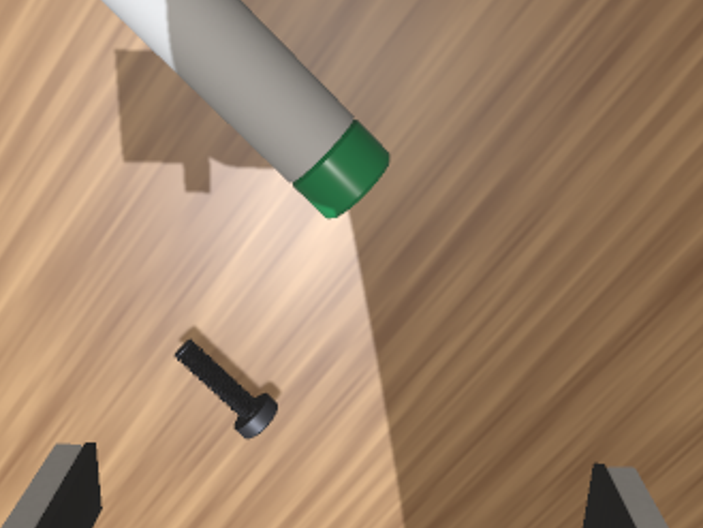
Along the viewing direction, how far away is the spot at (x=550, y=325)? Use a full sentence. The spot at (x=550, y=325) has a depth from the camera of 7.5 inches.
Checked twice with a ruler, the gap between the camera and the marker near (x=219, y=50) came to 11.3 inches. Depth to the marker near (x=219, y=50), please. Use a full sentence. The distance from the camera to the marker near (x=219, y=50) is 11.3 inches.
